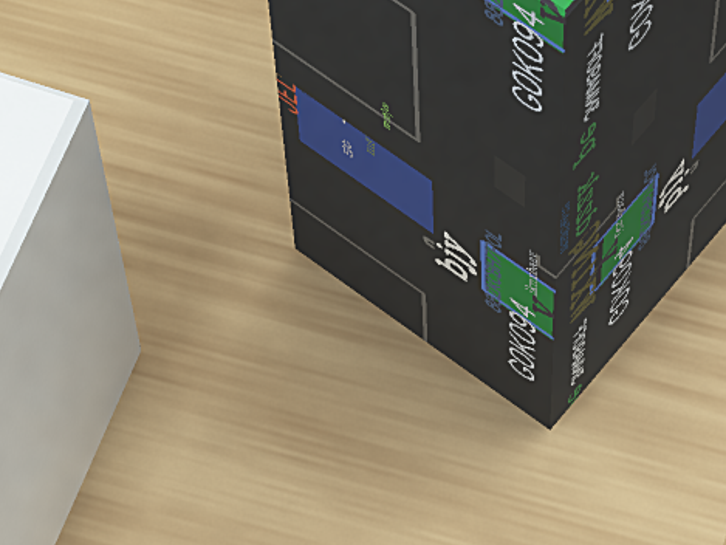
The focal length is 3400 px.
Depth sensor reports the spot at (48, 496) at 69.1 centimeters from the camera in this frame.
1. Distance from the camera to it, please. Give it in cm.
The depth is 69.1 centimeters.
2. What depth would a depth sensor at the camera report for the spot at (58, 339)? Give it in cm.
That's 66.2 centimeters.
